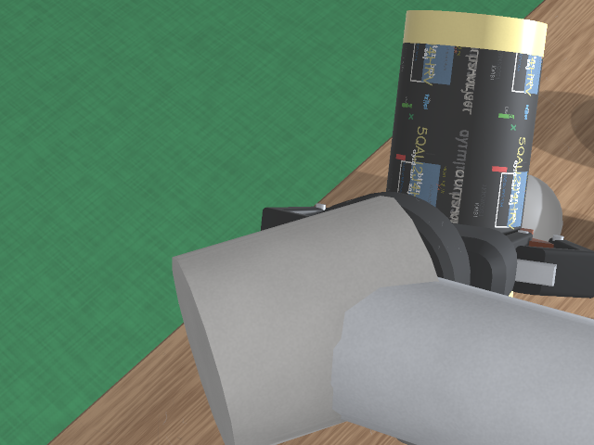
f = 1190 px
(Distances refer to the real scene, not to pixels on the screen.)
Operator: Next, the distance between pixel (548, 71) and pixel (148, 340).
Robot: 91cm
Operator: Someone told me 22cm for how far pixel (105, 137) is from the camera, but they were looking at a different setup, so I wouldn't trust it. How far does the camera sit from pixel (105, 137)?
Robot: 191.6cm
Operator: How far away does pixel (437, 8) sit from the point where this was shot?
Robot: 208.2cm
